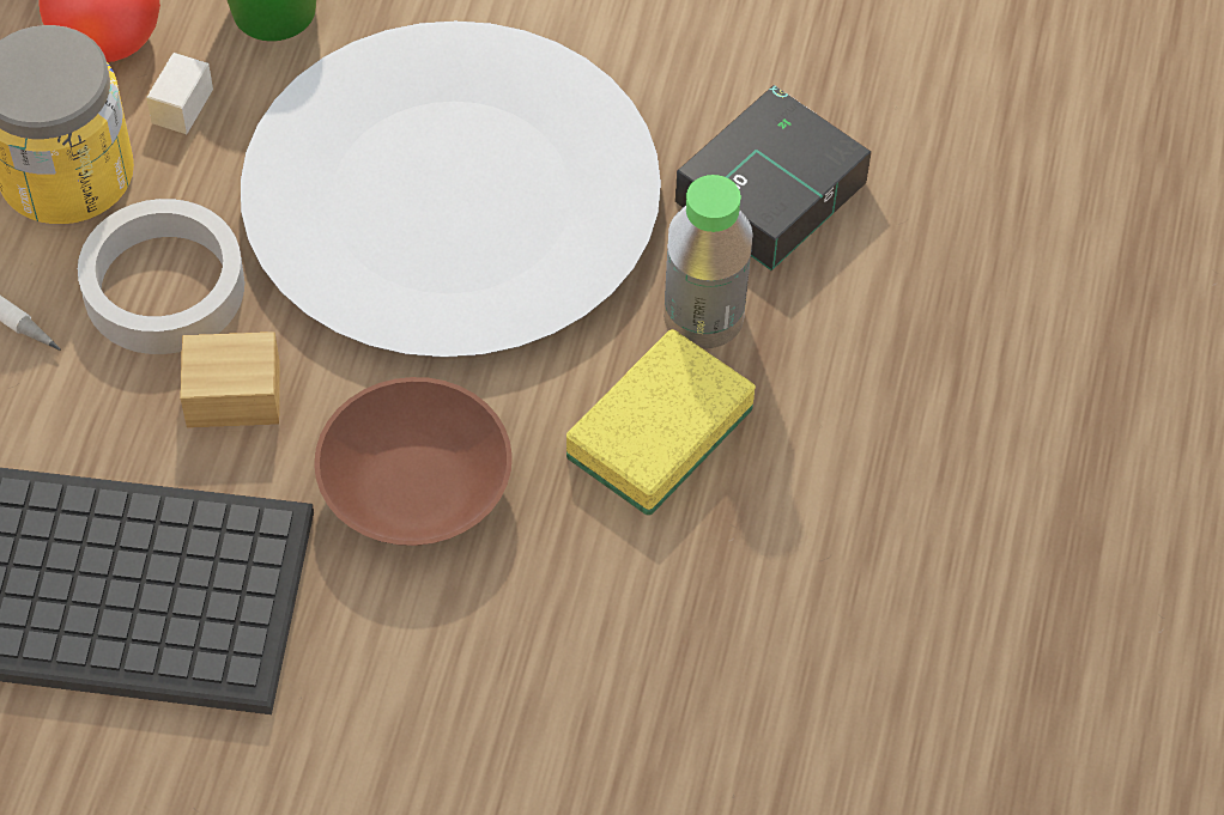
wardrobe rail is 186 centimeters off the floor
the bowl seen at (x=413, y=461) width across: 11 centimeters.
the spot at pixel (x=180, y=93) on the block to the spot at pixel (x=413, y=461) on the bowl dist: 29 centimeters.
